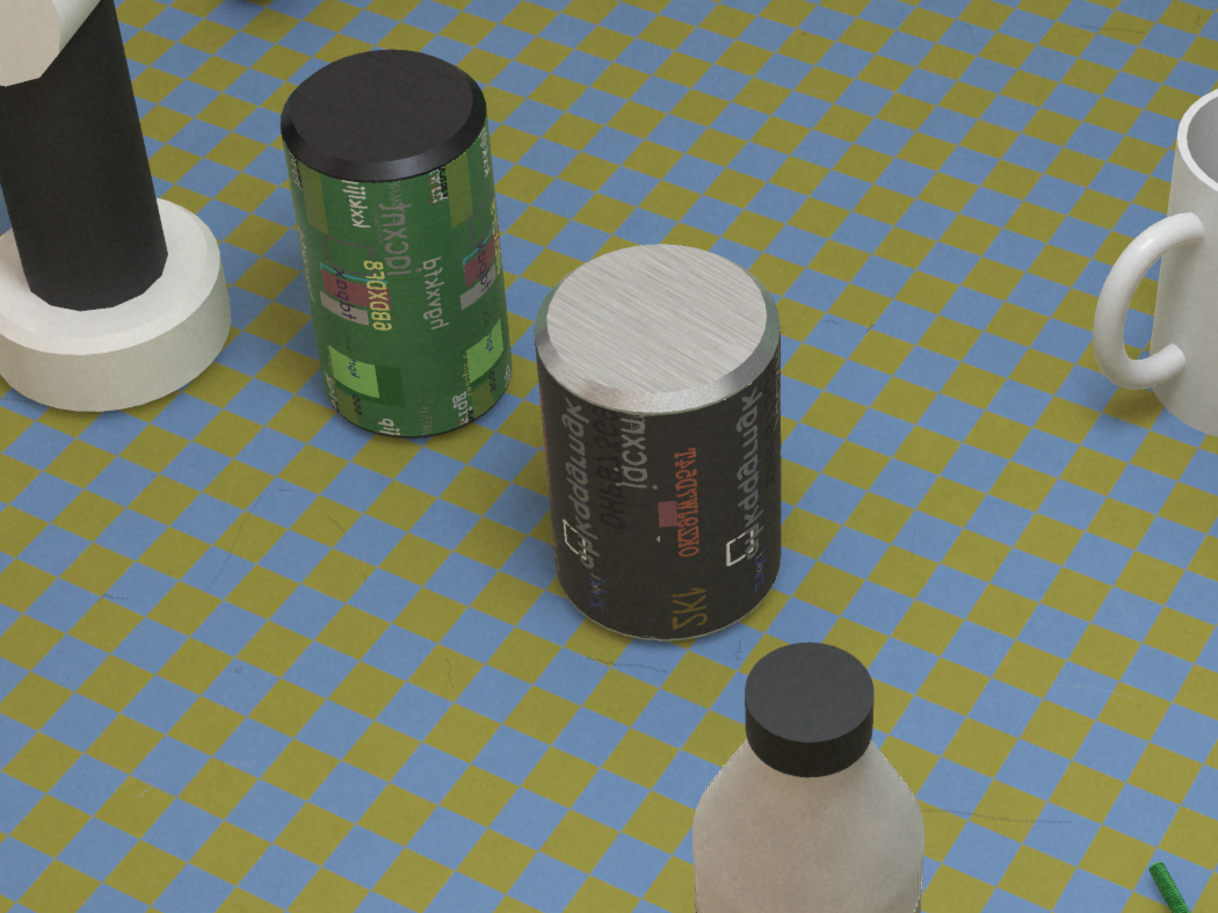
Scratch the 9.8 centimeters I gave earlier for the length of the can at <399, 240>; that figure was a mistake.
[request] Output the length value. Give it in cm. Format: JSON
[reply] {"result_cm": 13.2}
